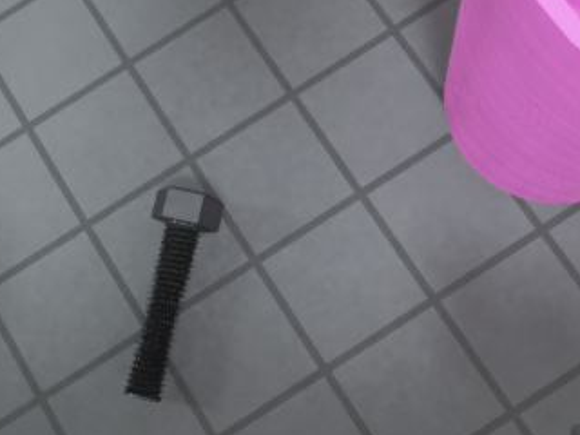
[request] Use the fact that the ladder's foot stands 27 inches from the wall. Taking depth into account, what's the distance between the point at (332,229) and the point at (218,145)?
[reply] 1.5 inches
